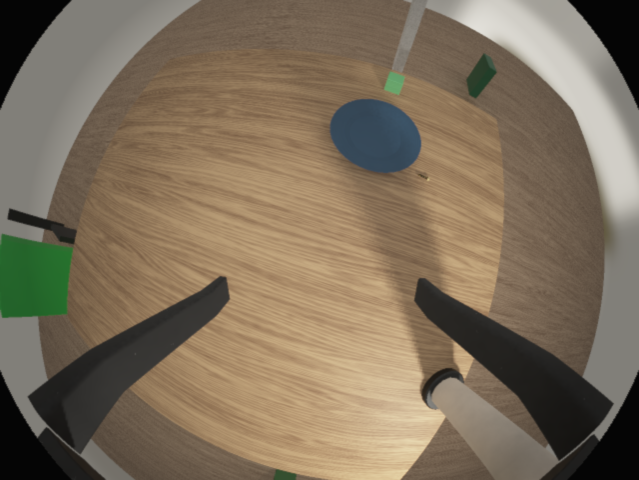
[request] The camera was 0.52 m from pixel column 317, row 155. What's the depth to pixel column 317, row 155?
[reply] 0.52 m, as you mentioned.
